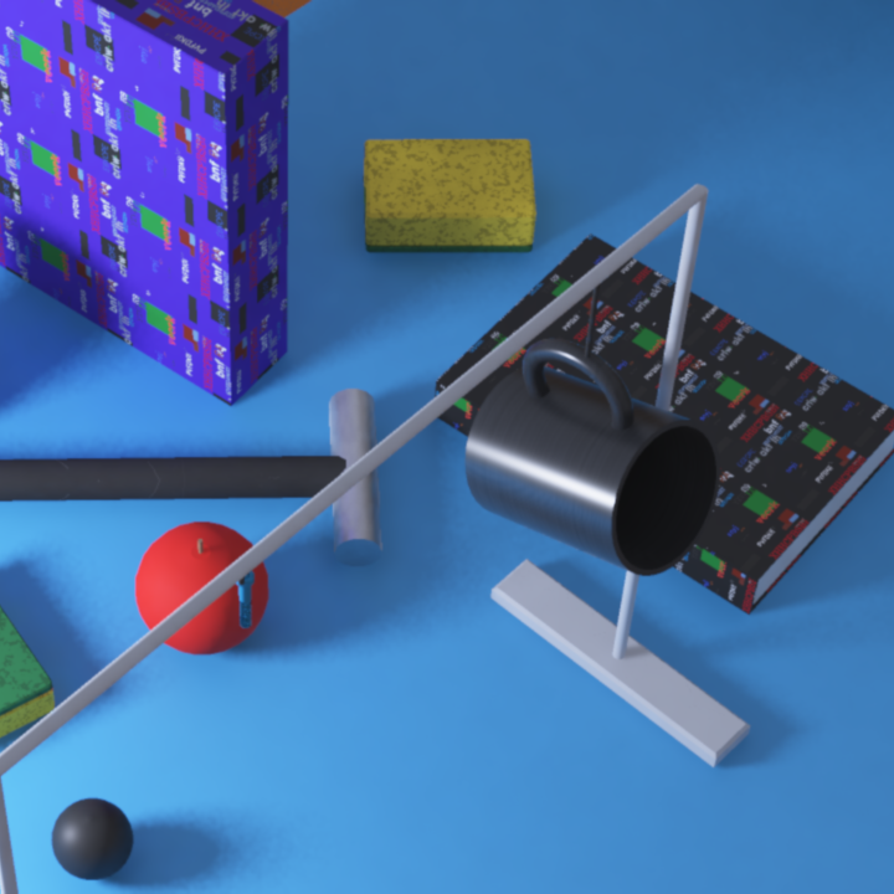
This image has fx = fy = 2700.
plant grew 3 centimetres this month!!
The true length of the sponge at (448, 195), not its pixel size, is 11 centimetres.
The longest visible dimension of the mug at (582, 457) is 12 centimetres.
